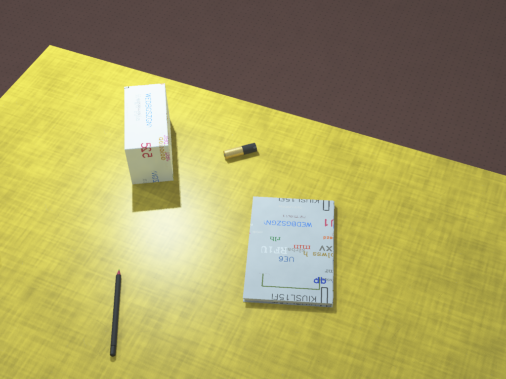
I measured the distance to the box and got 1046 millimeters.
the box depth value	1046 millimeters
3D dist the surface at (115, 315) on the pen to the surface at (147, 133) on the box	265 millimeters
